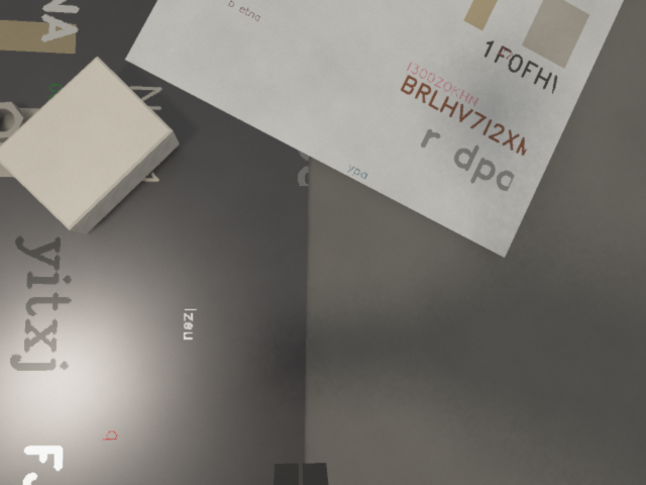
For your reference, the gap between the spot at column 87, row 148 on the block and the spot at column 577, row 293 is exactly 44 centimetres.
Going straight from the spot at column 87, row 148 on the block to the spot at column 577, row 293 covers 44 centimetres.
